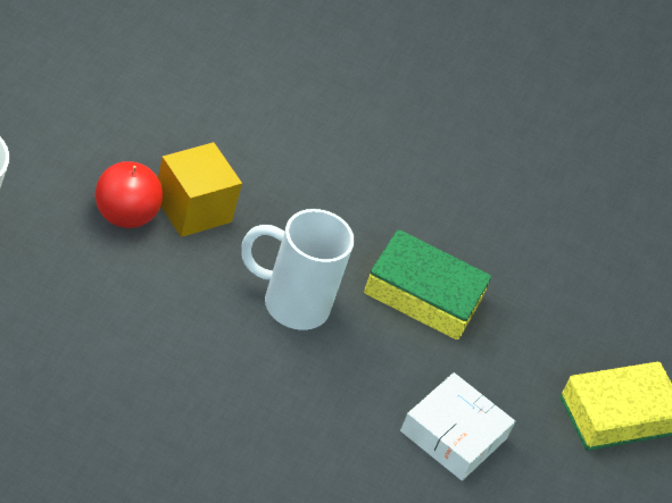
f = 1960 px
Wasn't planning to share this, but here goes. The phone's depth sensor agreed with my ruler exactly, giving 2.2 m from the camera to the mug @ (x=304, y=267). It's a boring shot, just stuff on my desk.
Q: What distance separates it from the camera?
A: 2.2 m
